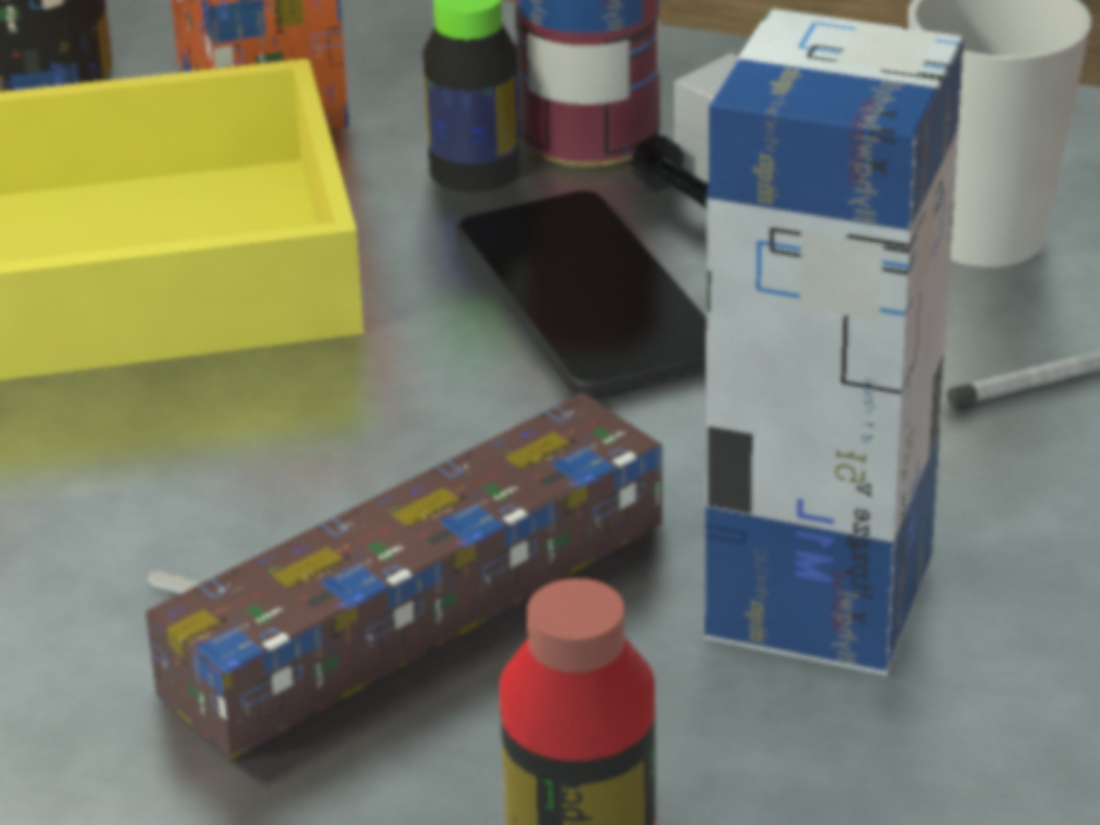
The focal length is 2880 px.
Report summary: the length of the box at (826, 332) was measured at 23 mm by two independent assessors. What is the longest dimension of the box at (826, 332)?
23 mm can't be right. It looks like about 23 cm.

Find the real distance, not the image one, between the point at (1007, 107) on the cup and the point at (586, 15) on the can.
20 cm.

